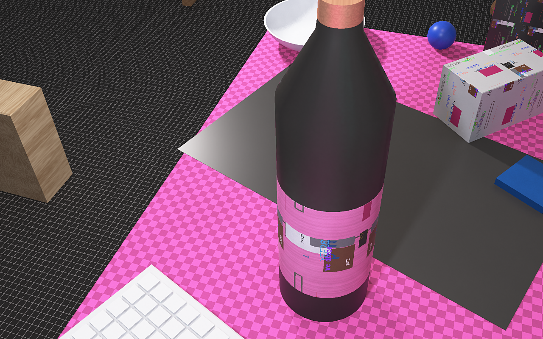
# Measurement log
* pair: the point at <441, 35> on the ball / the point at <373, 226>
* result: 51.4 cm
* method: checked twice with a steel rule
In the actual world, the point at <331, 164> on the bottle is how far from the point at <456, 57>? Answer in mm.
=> 585
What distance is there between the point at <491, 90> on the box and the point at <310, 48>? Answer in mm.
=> 400
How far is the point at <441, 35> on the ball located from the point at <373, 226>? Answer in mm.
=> 514
